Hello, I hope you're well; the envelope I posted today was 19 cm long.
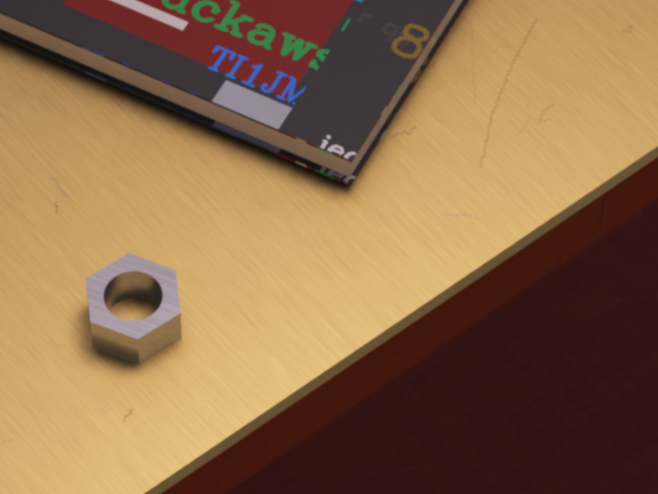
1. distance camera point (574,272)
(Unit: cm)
187 centimeters.
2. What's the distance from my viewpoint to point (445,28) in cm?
115.4 centimeters.
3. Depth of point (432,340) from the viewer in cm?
111.7 centimeters.
